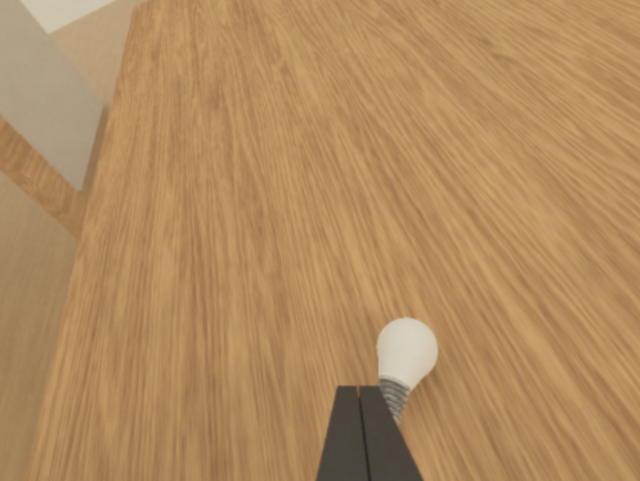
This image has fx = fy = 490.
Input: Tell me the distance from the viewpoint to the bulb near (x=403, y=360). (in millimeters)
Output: 168 millimeters.
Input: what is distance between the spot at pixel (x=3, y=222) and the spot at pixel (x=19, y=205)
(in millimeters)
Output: 97 millimeters.
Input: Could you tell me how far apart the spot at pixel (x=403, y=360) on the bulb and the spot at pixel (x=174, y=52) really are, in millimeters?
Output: 438 millimeters.
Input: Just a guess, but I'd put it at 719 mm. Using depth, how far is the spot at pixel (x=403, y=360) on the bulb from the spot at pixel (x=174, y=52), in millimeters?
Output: 438 millimeters.
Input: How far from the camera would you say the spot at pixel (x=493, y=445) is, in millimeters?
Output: 159 millimeters.
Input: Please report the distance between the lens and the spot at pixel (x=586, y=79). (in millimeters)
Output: 246 millimeters.
